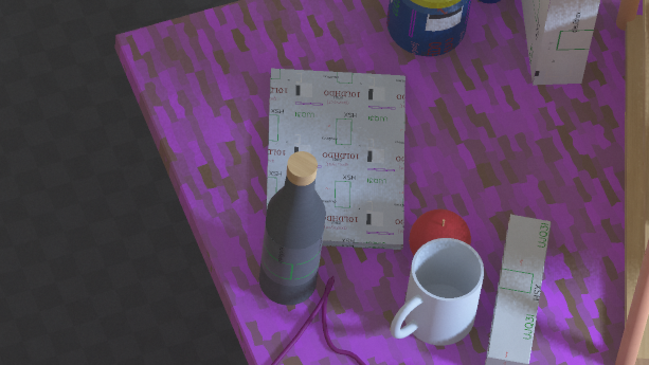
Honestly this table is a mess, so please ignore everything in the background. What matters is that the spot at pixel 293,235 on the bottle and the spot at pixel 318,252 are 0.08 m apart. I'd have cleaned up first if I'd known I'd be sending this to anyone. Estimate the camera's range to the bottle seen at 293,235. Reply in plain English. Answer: The z-distance from the camera to the bottle seen at 293,235 is 5.37 m.
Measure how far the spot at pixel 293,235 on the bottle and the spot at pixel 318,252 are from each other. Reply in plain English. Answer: The spot at pixel 293,235 on the bottle and the spot at pixel 318,252 are 0.08 m apart.
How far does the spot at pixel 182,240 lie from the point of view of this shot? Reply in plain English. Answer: The distance between the lens and the spot at pixel 182,240 is 6.52 m.
